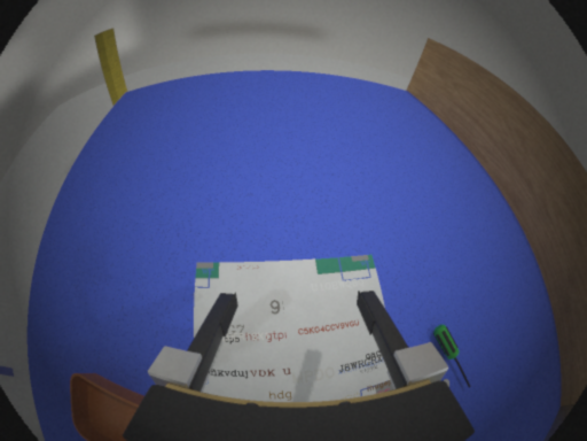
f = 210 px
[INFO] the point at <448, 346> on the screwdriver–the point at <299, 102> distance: 54.1 cm
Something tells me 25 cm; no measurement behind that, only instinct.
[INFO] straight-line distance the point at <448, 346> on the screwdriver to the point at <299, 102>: 54.1 cm
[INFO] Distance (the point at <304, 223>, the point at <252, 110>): 29.3 cm
